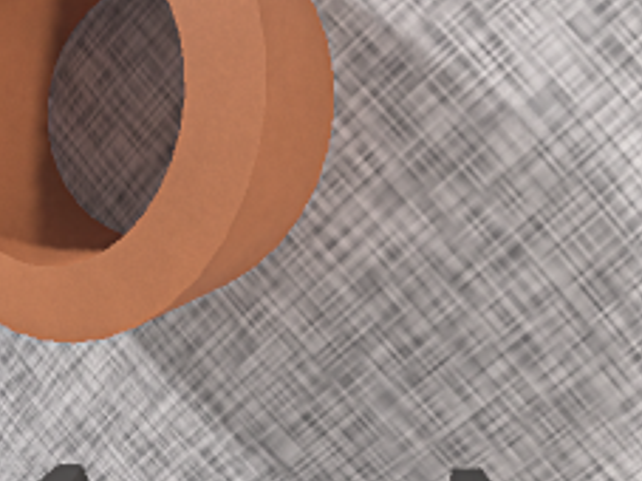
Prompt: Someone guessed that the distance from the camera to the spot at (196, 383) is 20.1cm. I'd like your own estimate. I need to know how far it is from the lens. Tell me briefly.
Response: Estimated at 19.7cm.

